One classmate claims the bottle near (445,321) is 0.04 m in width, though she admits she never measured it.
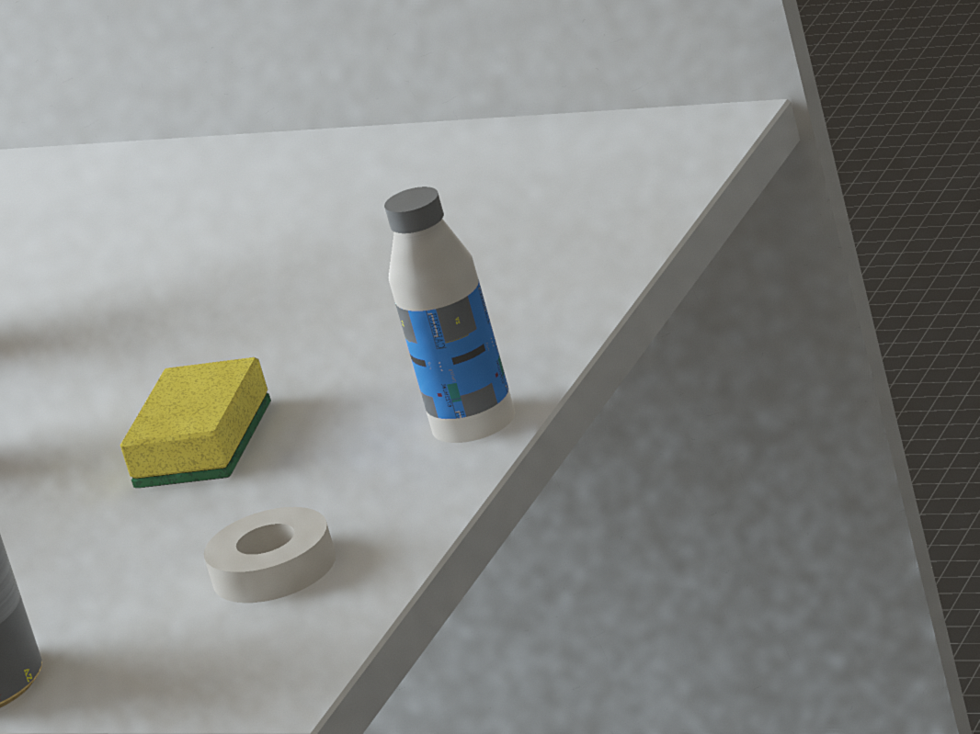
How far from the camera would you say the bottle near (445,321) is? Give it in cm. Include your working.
Physical span ≈ 4.6 cm
Edge pixels: (402, 325), (484, 302)
Apparent span = √((484 − 402)² + (325 − 302)²) = 85 px
Focal length ≈ 4840 px
Distance = focal length × physical span / apparent span = 4840 × 4.6 / 85 = 261.9 cm
